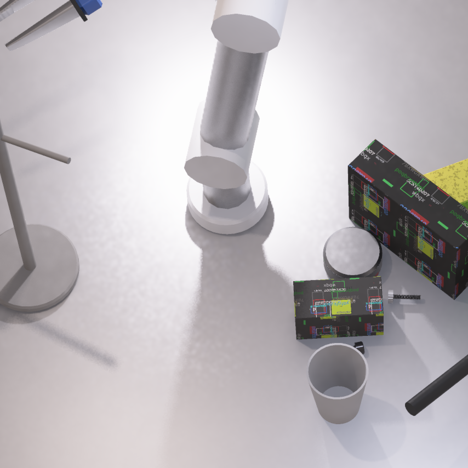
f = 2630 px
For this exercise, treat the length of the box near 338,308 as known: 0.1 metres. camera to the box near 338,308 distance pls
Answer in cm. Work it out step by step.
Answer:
Actual size = 10.0 cm (your figure)
Edge pixels: (295, 310), (382, 305)
Size in the image = sqrt((382 - 295)^2 + (310 - 305)^2) = 87 px
Distance = focal length * actual size / size in the image = 2630 * 10.0 / 87 = 302.3 cm
